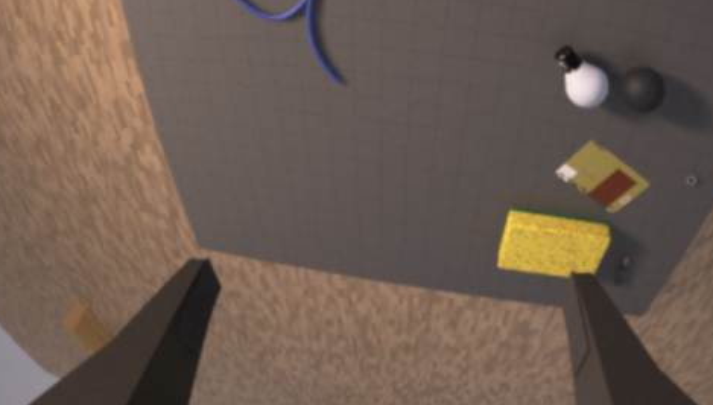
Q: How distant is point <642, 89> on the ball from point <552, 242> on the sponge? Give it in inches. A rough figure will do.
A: Around 8 in.
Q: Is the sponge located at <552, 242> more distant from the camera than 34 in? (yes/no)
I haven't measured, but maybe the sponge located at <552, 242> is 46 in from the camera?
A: No.
